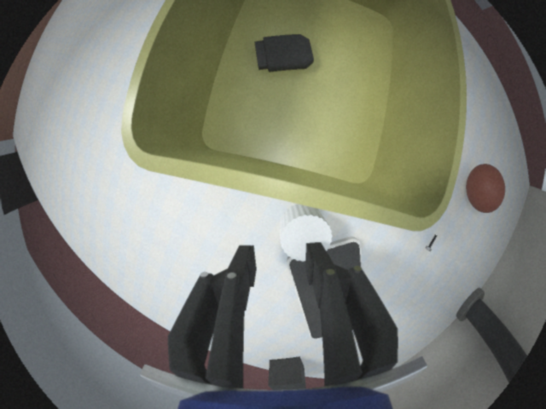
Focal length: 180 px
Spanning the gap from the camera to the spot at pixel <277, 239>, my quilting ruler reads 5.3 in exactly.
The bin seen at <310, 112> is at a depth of 4.2 in.
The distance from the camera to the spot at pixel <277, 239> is 5.3 in.
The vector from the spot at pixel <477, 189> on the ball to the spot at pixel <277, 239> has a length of 7.4 in.
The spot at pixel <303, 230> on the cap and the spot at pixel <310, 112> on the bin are 2.9 in apart.
